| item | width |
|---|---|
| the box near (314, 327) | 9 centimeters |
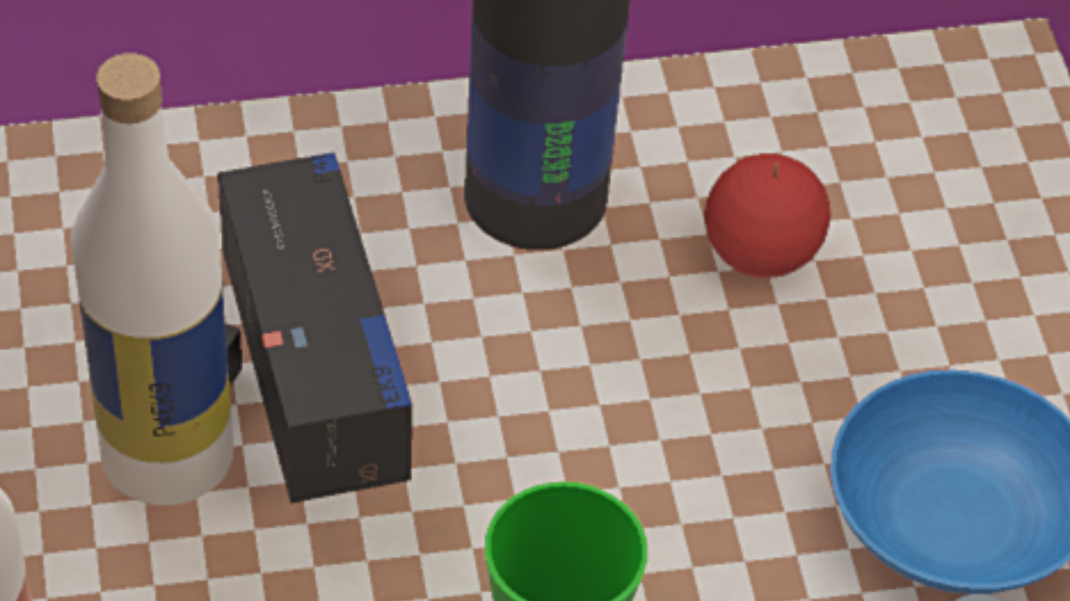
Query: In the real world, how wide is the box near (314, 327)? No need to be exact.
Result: 9 centimeters
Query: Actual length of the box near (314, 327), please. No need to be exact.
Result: It's 24 centimeters long.
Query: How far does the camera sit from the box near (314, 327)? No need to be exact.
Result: The camera is 174 centimeters from the box near (314, 327).
